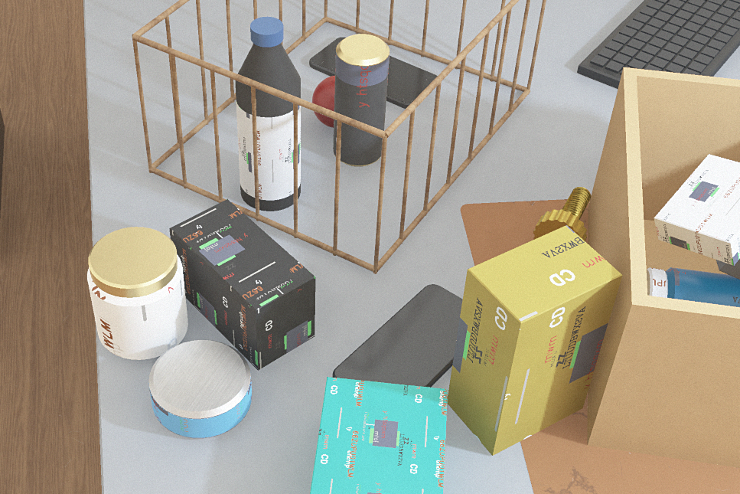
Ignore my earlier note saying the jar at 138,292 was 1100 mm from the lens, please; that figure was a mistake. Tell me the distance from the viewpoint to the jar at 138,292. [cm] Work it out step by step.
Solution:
Actual size ≈ 11.5 cm
Endpoints: (126, 227), (150, 358)
Size in the image = √((150 - 126)² + (358 - 227)²) = 133 px
Focal length ≈ 1090 px
Distance = focal length · actual size / size in the image = 1090 · 11.5 / 133 = 94.2 cm
